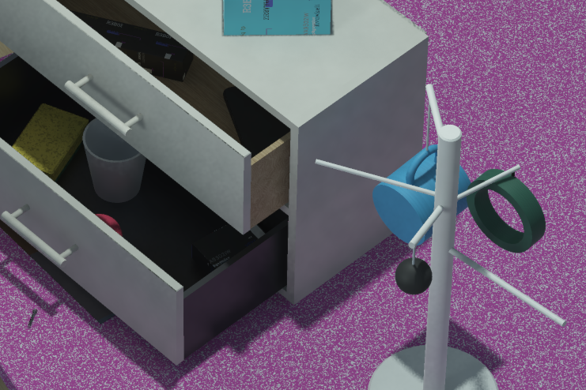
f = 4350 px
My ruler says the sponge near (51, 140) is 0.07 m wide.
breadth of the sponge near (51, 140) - 0.07 m.
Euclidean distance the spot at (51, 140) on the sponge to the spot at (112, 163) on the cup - 0.13 m.
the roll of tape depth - 4.75 m.
